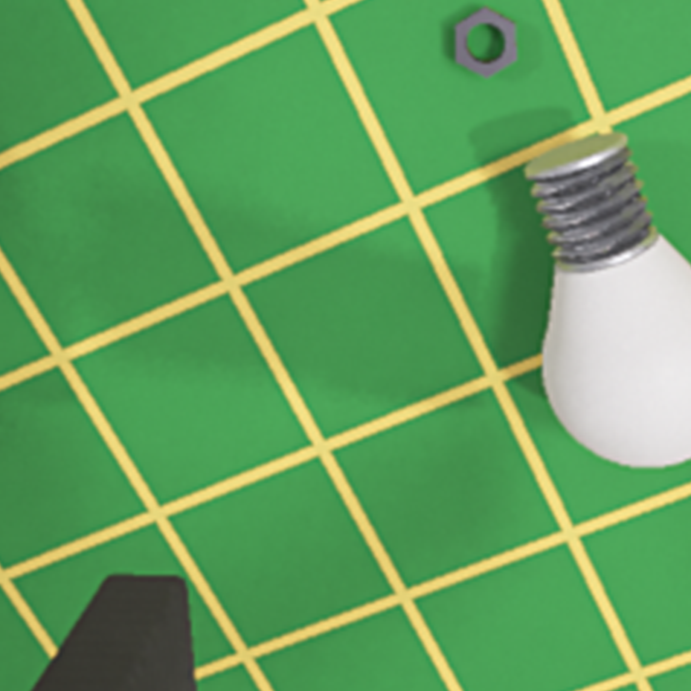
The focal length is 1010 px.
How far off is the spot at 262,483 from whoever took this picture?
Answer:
Estimated at 7.9 inches.
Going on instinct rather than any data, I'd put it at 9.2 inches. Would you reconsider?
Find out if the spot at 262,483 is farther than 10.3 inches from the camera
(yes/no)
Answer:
No
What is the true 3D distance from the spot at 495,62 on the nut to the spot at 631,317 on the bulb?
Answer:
Roughly 1.8 inches in a straight line.
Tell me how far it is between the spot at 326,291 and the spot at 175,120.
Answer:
That's roughly 1.5 inches.
